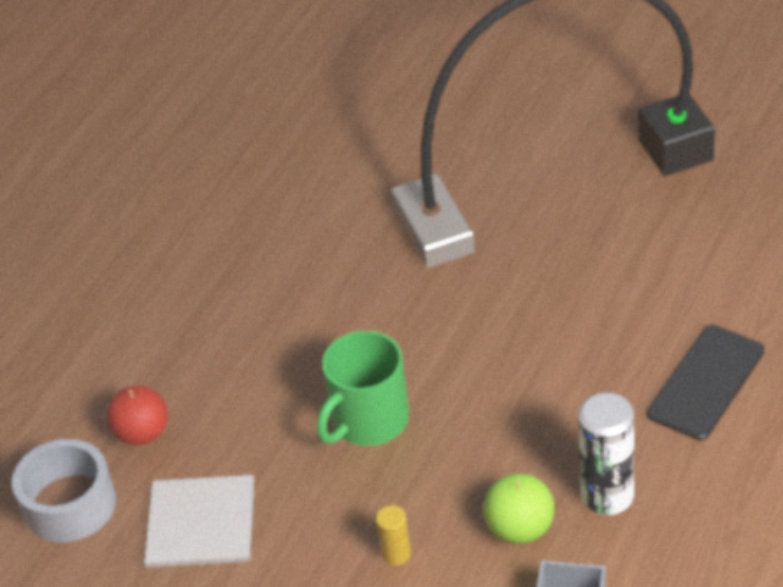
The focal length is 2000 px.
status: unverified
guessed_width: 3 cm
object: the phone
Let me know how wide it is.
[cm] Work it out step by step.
Depth ≈ 210.6 cm
Endpoints: (679, 364), (733, 400)
Apparent span = √((733 - 679)² + (400 - 364)²) = 65 px
Actual span = depth × apparent span / focal length = 210.6 × 65 / 2000 = 6.8 cm
